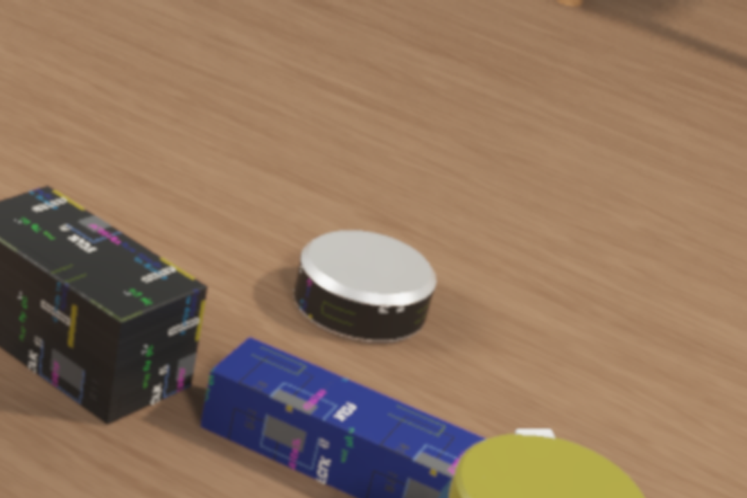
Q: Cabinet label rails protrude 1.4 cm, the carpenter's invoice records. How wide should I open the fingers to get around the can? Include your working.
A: Depth: about 97.2 cm
Edge pixels: (299, 270), (430, 303)
Span in pixels = sqrt((430 - 299)^2 + (303 - 270)^2) = 135 px
Focal length: about 1600 px
Real span = depth * span in pixels / focal length = 97.2 * 135 / 1600 = 8.2 cm
